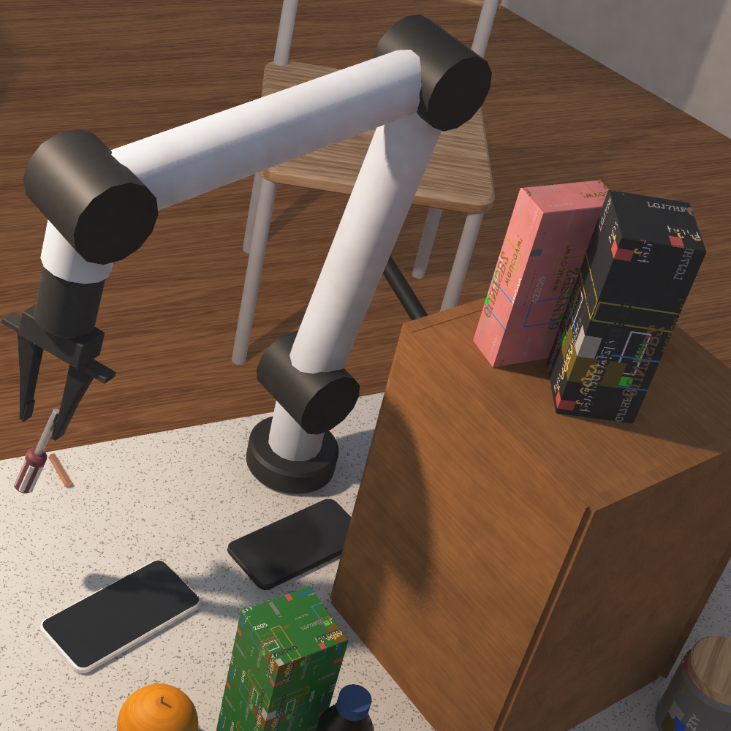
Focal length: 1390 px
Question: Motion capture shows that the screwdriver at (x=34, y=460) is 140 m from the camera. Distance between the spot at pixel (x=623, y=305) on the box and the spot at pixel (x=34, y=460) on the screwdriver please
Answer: My estimate is 59.5 cm.

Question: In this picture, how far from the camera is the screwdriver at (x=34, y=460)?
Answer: About 135.7 cm, going by the photo. Is 140 m a typo?

